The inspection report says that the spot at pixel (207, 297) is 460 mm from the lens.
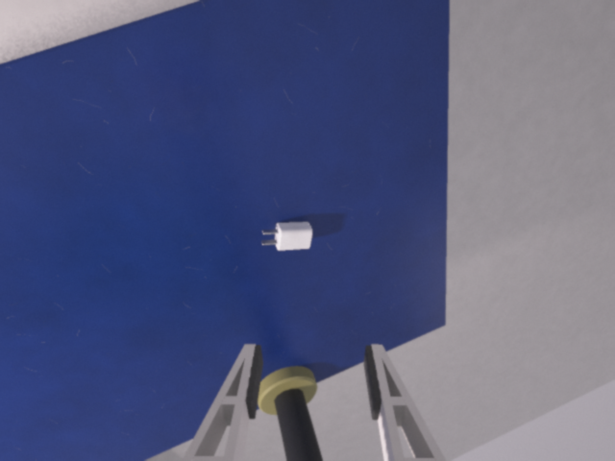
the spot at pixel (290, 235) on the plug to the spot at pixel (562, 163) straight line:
2414 mm
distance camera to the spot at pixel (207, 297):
460 mm
